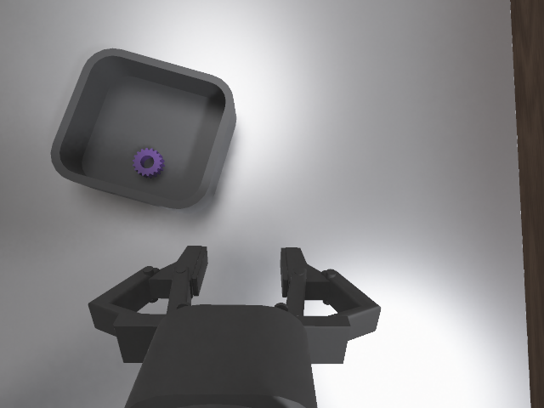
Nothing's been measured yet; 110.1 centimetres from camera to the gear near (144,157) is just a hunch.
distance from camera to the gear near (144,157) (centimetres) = 27
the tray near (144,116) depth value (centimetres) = 28.1
